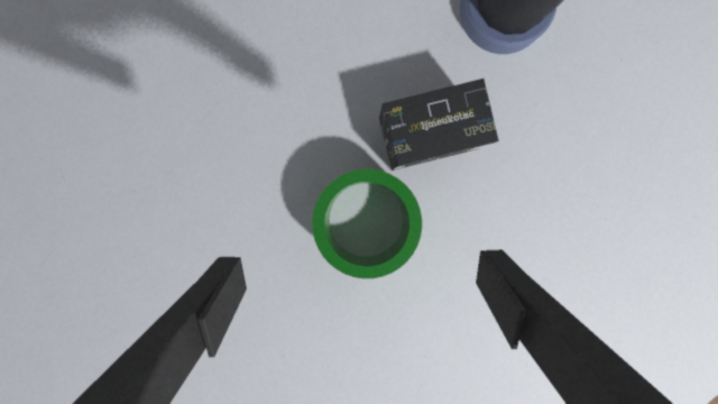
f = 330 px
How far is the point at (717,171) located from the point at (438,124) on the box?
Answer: About 30.9 cm.
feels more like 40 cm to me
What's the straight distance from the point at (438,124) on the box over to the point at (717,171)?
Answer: I'd say 30.9 cm.
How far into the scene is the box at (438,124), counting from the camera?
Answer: I'd say 28.1 cm.
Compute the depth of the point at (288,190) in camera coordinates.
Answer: Estimated at 33.9 cm.
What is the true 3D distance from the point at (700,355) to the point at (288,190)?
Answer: Approximately 46.3 cm.
